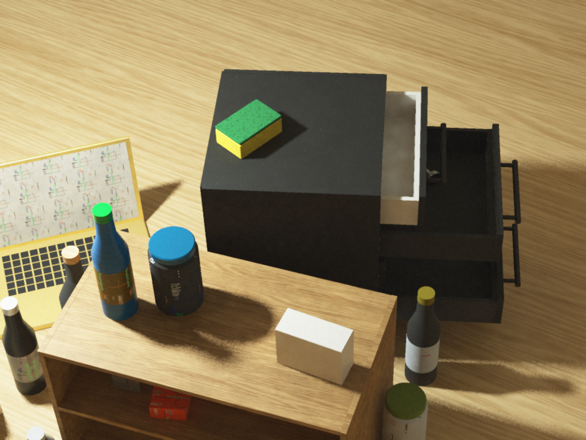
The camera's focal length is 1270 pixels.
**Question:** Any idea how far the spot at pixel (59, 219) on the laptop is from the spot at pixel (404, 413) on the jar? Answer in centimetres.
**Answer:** 87

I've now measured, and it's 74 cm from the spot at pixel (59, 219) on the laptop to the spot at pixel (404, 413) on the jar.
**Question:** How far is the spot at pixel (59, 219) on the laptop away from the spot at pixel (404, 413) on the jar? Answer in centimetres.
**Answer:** 74

